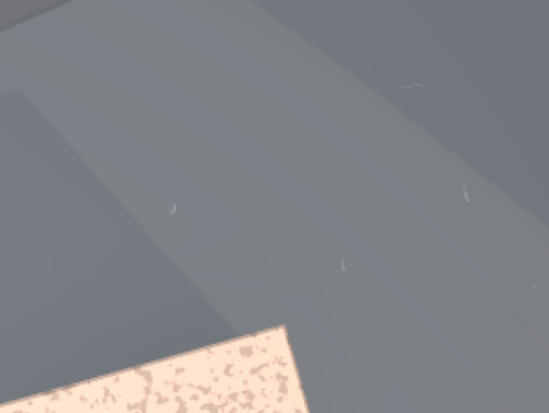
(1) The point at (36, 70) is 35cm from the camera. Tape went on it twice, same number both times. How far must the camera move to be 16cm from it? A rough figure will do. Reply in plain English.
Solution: That comes to 19cm.
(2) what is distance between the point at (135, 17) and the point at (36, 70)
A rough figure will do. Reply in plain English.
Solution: The segment joining the point at (135, 17) and the point at (36, 70) has a length of 4cm.
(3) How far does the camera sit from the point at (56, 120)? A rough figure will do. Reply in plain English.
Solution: The point at (56, 120) has a depth from the camera of 35cm.
